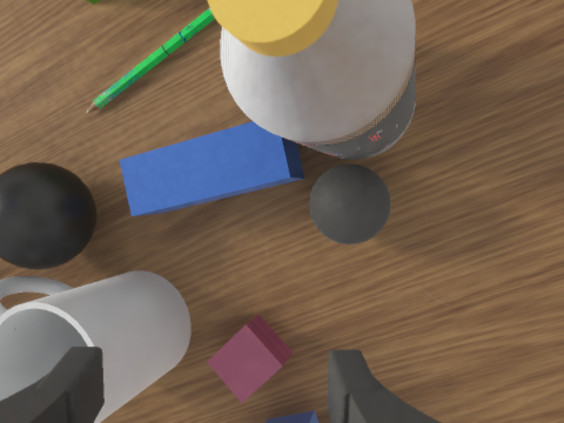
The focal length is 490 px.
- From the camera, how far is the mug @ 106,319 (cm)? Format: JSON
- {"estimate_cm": 24.2}
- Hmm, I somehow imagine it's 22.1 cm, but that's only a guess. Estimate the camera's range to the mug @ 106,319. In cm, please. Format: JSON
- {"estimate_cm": 24.2}
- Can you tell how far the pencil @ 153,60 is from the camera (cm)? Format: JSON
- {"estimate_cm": 30.4}
